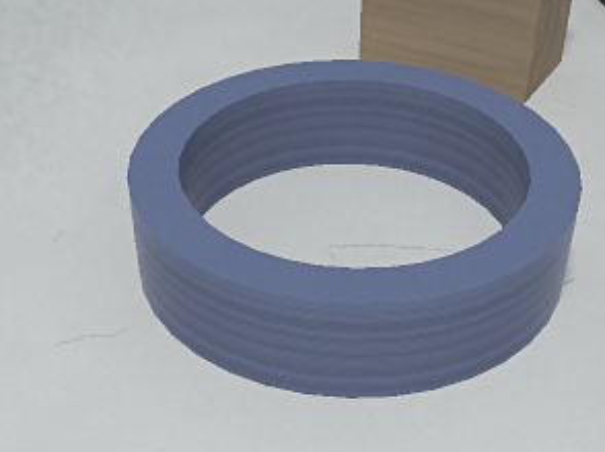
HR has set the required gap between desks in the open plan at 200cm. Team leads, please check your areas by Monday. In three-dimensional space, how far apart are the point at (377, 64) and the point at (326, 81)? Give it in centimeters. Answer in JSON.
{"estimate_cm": 1.6}
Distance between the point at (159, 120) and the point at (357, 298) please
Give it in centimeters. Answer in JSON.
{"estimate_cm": 7.8}
